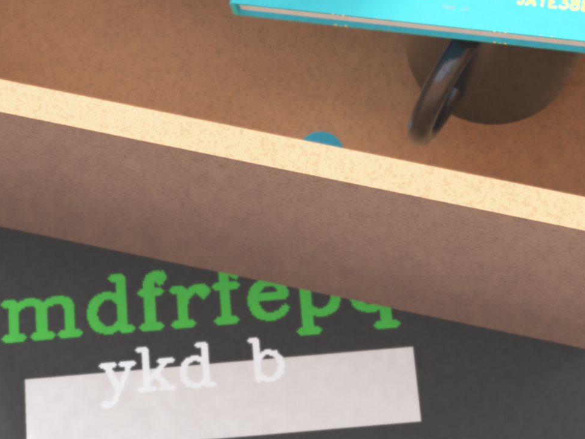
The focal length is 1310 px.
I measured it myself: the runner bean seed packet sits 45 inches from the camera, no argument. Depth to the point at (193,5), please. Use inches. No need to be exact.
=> 24
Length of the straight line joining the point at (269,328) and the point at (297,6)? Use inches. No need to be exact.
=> 6
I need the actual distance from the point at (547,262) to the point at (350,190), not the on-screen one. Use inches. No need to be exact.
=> 3
